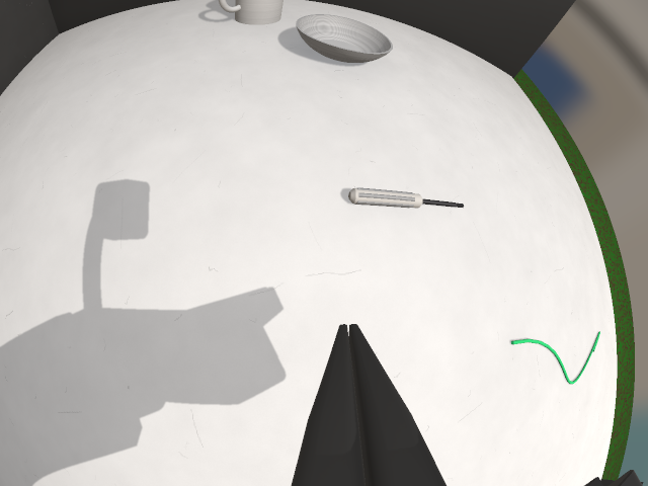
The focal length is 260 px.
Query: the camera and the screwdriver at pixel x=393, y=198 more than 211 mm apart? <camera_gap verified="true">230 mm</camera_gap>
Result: Yes
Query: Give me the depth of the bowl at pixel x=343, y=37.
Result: ~357 mm
